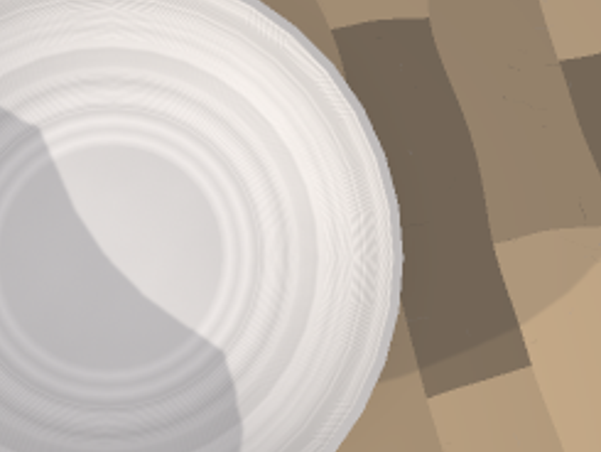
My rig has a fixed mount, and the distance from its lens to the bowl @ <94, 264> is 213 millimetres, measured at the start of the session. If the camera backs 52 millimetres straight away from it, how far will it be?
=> 265 millimetres
